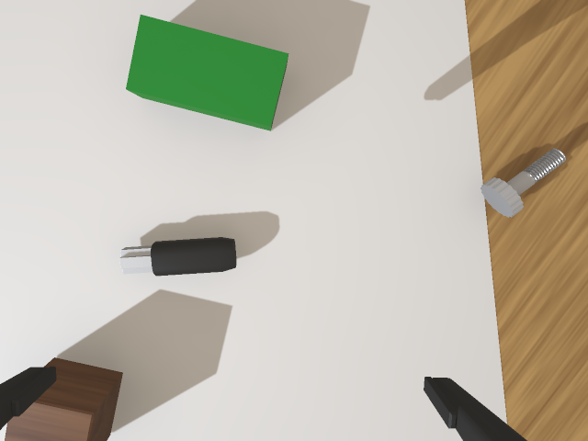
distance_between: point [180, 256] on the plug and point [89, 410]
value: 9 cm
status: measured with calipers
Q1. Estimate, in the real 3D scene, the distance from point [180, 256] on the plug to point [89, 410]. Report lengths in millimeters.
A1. 90 millimeters

